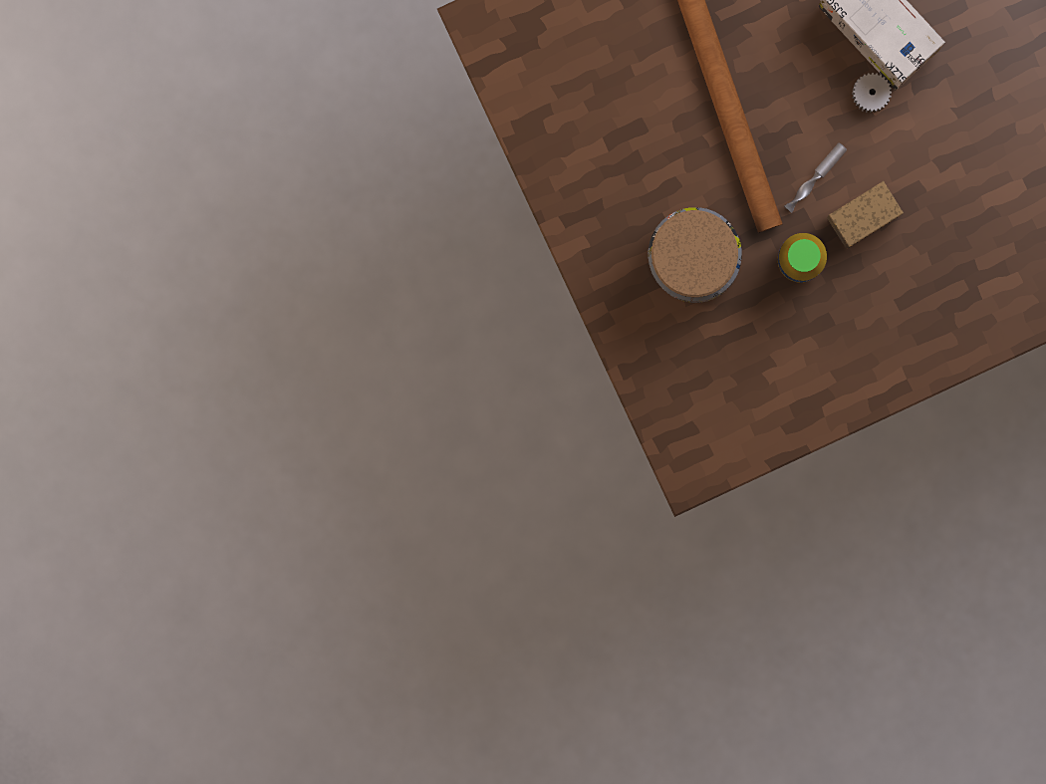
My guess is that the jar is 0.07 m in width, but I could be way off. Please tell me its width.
about 0.09 m

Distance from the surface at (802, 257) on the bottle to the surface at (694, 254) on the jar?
about 0.1 m

